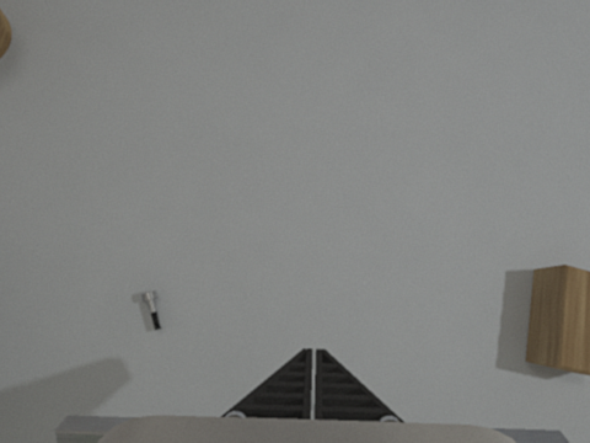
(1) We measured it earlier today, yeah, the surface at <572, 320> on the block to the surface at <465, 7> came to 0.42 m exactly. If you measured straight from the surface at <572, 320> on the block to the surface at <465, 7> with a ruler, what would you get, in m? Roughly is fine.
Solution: 0.42 m.
